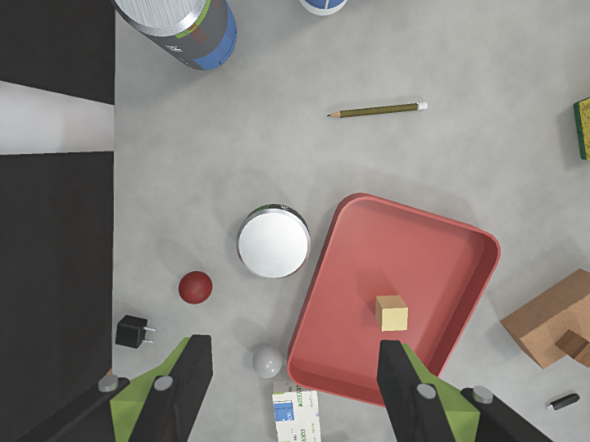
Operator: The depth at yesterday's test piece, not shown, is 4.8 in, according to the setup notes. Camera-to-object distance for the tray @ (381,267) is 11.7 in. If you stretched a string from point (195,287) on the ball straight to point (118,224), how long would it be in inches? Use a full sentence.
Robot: A string stretched from point (195,287) on the ball to point (118,224) would measure 4 in.
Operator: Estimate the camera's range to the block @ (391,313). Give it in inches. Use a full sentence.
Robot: The distance from the camera to the block @ (391,313) is 11.1 in.
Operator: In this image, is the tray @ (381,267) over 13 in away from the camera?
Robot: Nope
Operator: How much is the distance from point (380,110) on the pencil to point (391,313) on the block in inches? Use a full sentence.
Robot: The segment joining point (380,110) on the pencil and point (391,313) on the block has a length of 7.4 in.
